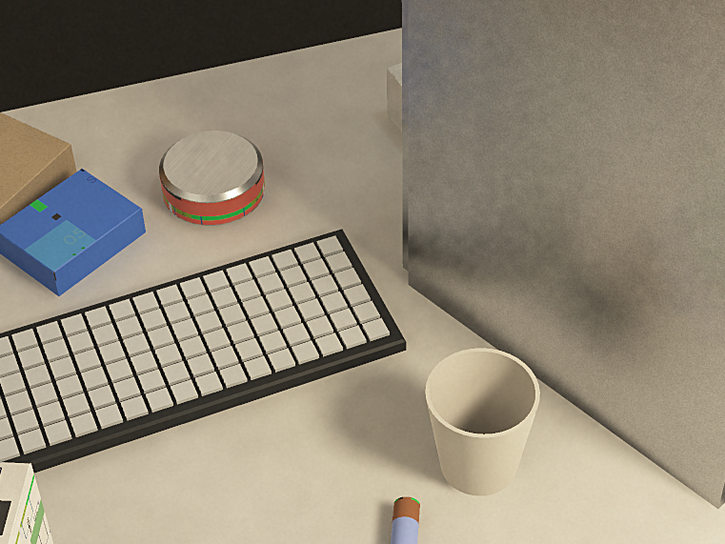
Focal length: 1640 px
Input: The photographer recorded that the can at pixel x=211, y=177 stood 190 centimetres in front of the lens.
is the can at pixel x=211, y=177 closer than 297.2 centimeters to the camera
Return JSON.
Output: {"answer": true}
